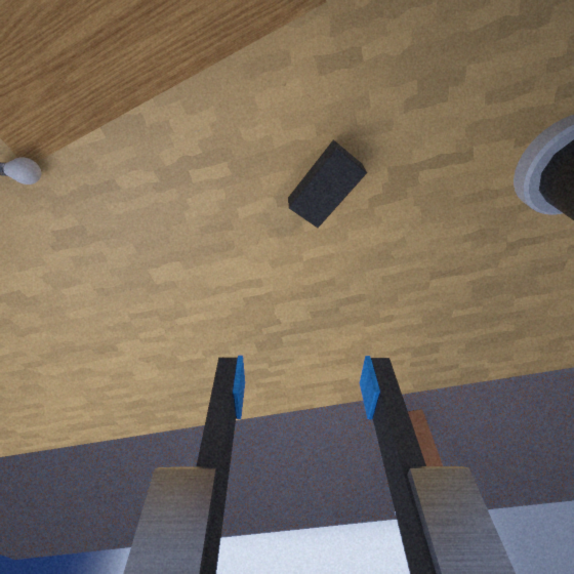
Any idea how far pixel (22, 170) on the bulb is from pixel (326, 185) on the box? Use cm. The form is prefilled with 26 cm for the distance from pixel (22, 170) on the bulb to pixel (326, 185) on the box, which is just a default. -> 27
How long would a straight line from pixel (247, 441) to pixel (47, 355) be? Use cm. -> 228.7
